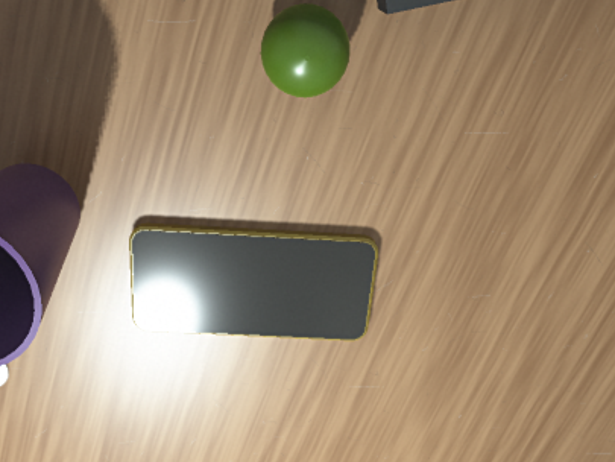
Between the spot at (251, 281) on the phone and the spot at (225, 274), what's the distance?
16 mm

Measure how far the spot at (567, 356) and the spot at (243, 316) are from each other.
207 mm

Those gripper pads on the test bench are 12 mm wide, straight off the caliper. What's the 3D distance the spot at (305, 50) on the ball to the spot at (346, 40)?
24 mm

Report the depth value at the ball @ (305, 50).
302 mm

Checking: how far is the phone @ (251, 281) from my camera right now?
383 mm

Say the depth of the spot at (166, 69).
344 mm

